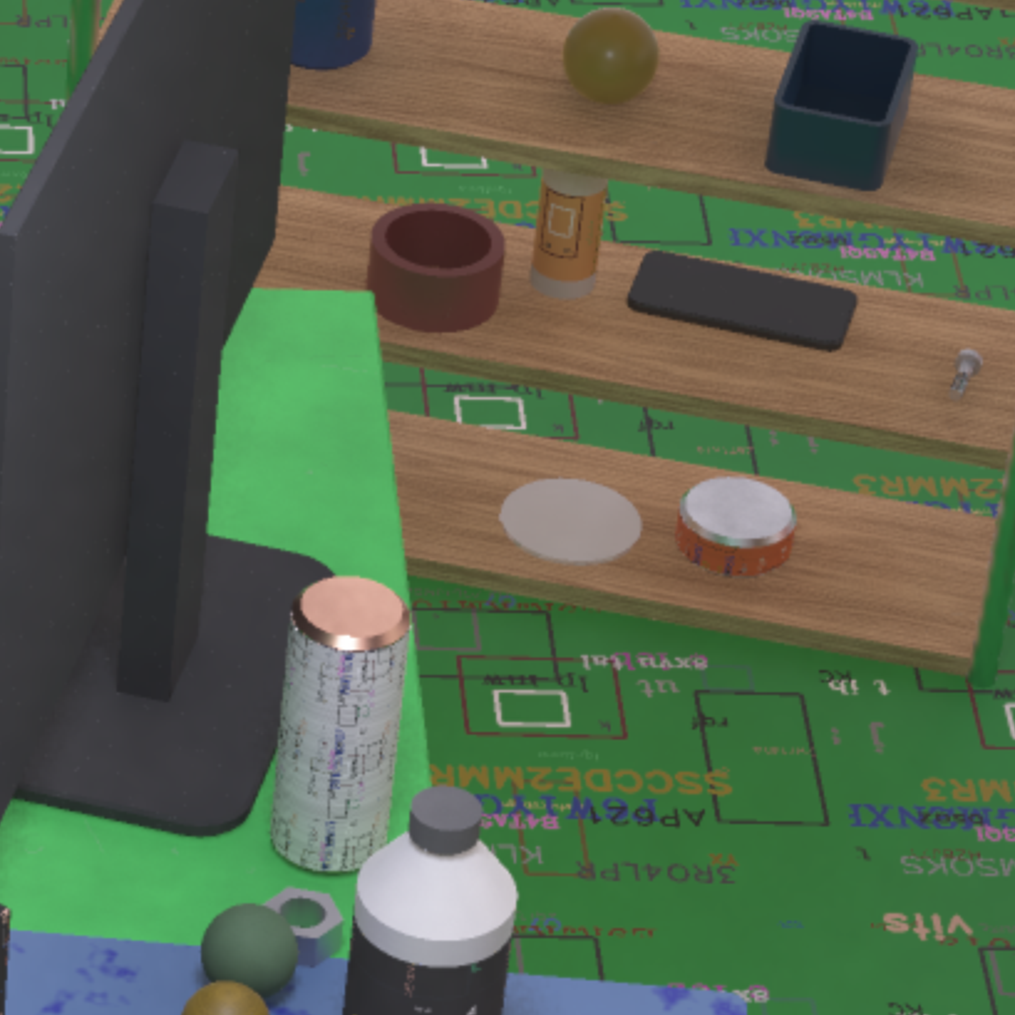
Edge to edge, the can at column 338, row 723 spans 0.05 m.
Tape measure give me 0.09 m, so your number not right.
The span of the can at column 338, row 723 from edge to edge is 0.09 m.
